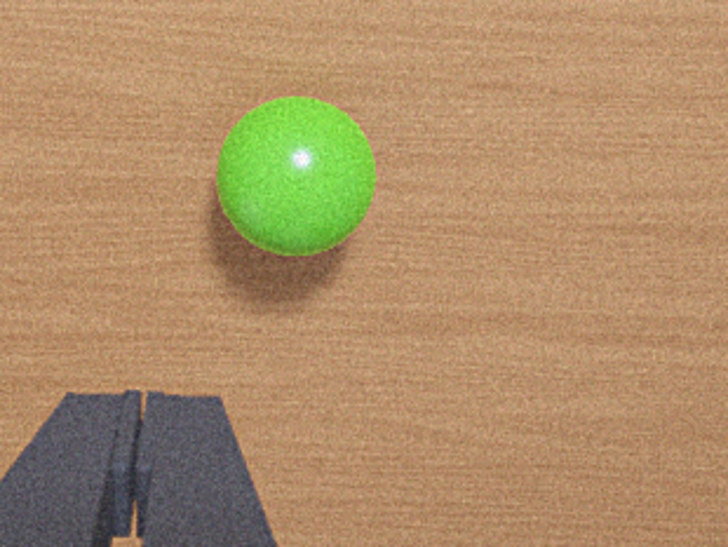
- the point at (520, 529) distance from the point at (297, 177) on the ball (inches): 6
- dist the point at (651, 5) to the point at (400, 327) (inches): 4
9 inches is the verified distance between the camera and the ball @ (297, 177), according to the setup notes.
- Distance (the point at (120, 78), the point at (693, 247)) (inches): 6
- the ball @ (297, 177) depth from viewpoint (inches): 9
